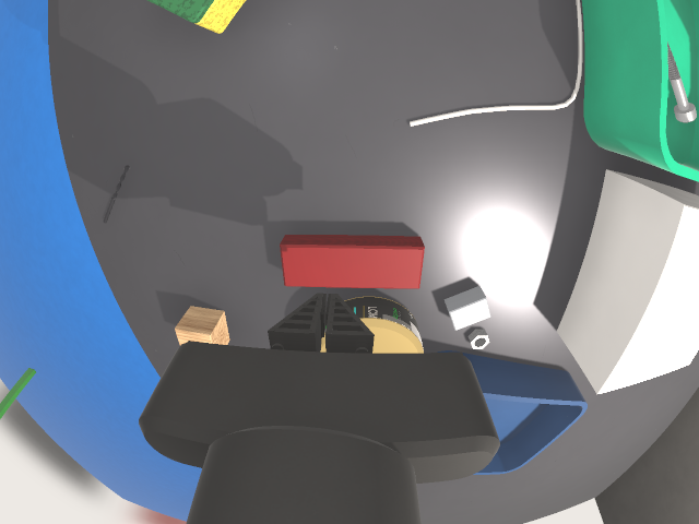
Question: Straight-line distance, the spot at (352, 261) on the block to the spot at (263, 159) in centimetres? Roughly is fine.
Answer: 9

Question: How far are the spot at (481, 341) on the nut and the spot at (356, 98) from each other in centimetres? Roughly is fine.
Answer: 22

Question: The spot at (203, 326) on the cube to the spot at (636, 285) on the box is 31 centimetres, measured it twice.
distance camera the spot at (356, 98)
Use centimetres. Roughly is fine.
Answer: 16

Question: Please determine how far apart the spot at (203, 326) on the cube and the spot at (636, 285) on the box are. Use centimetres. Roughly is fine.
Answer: 31

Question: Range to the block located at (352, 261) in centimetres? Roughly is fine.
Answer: 19

